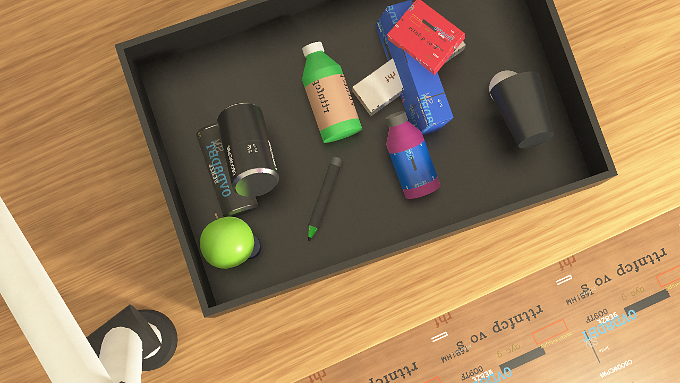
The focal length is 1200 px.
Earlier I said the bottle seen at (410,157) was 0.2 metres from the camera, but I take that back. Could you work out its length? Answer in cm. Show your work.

Depth ≈ 171.4 cm
Edges: (394, 113), (424, 195)
Size in pixels = √((424 - 394)² + (195 - 113)²) = 87 px
Physical size = depth · size in pixels / focal length = 171.4 · 87 / 1200 = 12.4 cm
